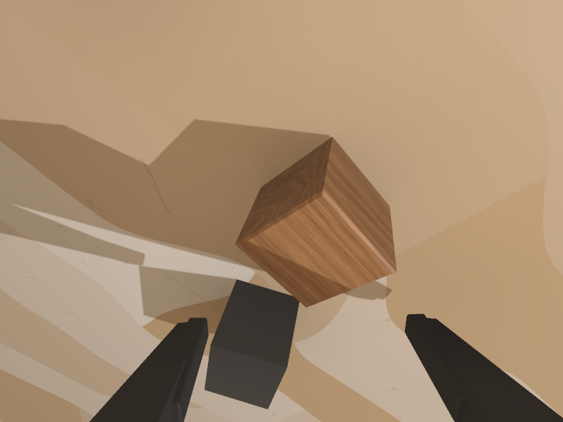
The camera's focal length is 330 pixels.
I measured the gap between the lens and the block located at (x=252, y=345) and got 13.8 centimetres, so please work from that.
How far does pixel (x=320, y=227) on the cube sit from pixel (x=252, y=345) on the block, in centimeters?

It comes to 7.4 centimetres.

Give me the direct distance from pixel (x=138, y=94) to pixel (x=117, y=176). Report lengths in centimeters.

4 centimetres

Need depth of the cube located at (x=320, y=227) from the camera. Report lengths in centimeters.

The depth is 8.9 centimetres.

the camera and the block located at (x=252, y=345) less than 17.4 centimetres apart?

Yep

